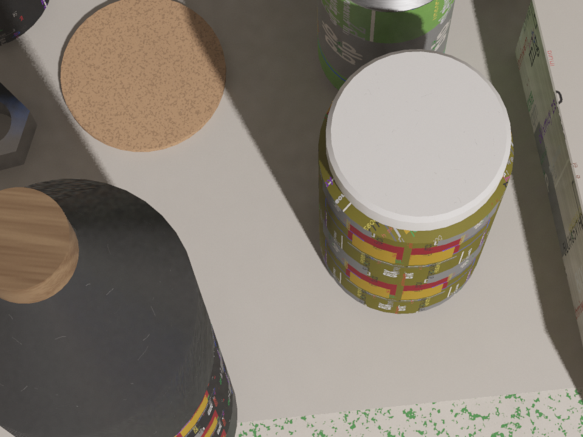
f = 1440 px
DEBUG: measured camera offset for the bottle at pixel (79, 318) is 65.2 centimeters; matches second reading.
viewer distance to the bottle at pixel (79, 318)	65.2 centimeters.
